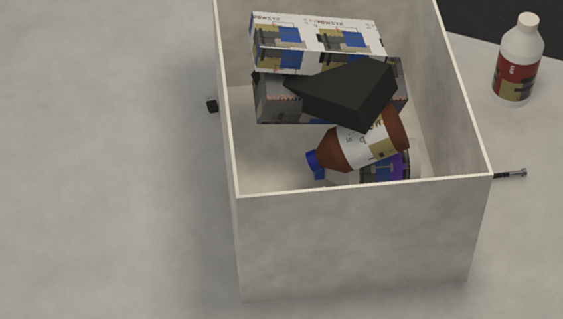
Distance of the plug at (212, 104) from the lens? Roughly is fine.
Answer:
Approx. 5 feet
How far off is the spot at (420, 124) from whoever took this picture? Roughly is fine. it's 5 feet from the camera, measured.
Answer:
5 feet
